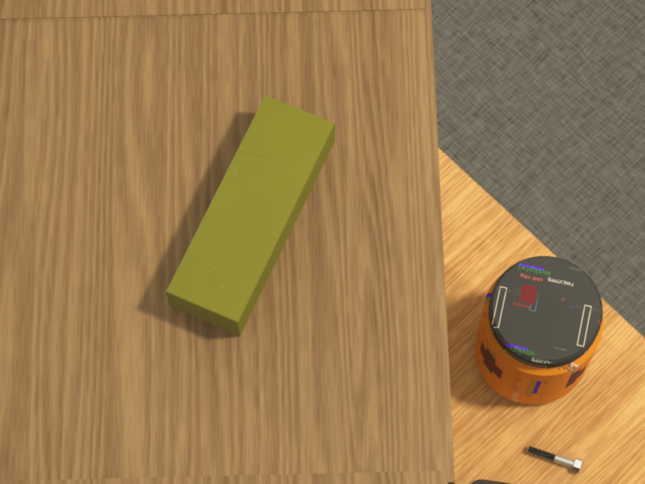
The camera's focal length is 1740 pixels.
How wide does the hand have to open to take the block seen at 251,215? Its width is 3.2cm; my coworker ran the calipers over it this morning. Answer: 3.2cm
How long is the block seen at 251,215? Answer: Approx. 9cm
